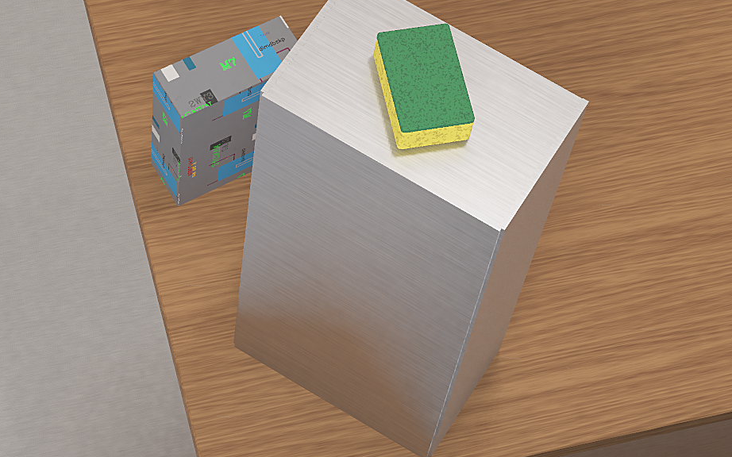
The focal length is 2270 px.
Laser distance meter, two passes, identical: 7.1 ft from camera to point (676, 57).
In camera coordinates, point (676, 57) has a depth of 7.1 ft.
